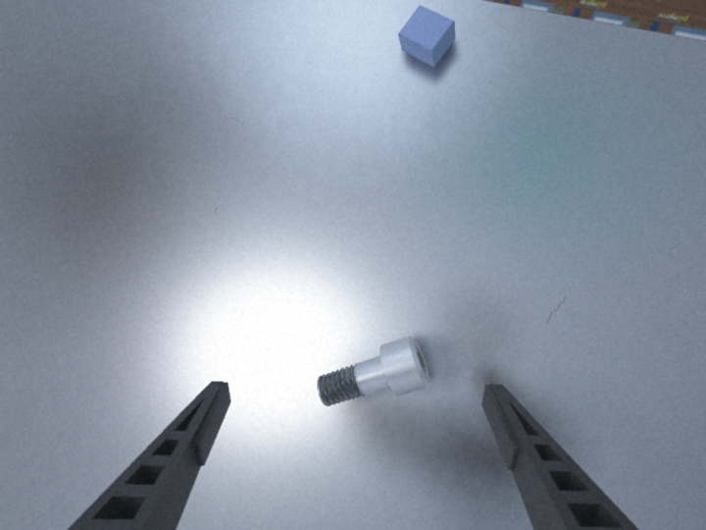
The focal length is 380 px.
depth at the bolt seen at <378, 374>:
17.6 cm.
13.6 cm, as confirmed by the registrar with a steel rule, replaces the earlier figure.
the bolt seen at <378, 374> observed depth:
13.6 cm.
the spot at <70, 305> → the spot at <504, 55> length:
24.2 cm.
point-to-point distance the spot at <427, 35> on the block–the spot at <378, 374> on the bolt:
13.5 cm.
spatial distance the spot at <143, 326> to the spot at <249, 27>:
16 cm.
